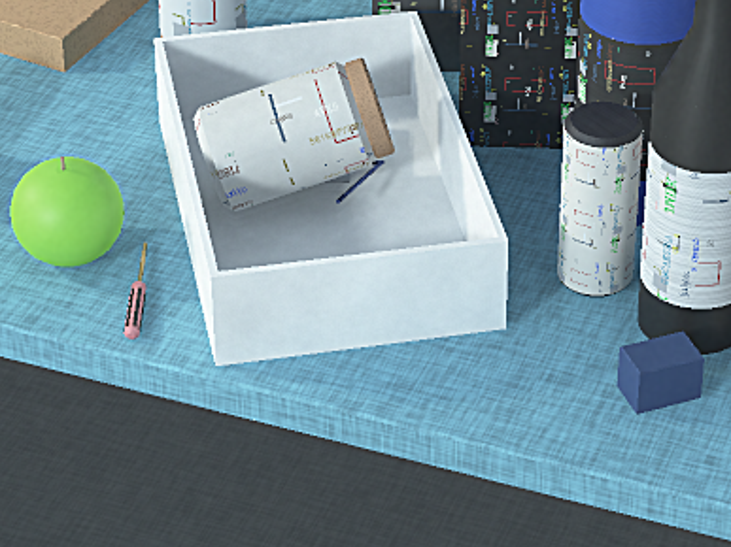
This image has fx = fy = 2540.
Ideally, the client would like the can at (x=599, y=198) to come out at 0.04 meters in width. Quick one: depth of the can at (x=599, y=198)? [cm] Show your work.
Real span ≈ 5.1 cm
Edge pixels: (562, 197), (638, 201)
Span in the image = sqrt((638 - 562)^2 + (201 - 197)^2) = 76 px
Distance from the camera = focal length * real span / span in the image = 2540 * 5.1 / 76 = 170.4 cm
